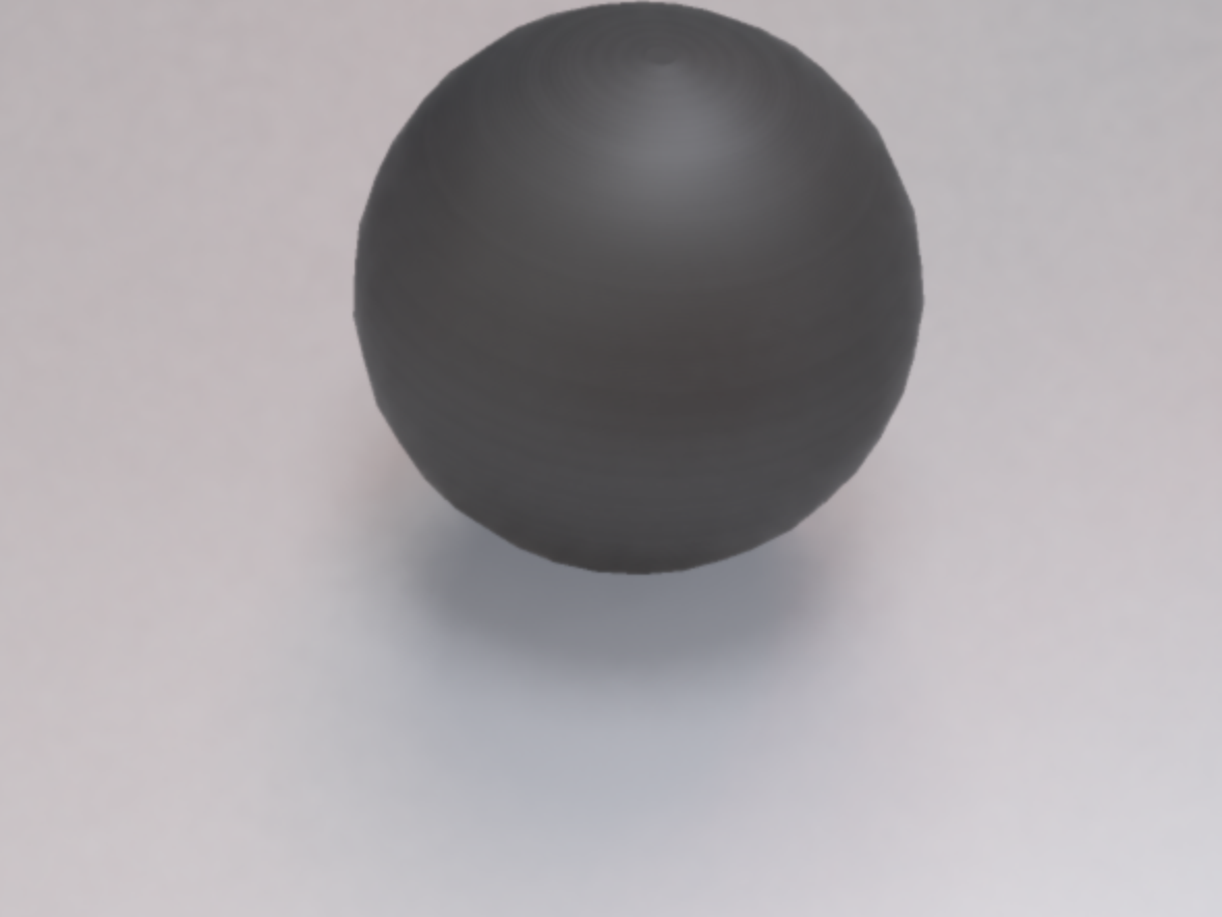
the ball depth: 278 millimeters.
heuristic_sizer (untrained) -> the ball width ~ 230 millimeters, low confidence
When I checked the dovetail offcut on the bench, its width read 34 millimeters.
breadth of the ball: 46 millimeters.
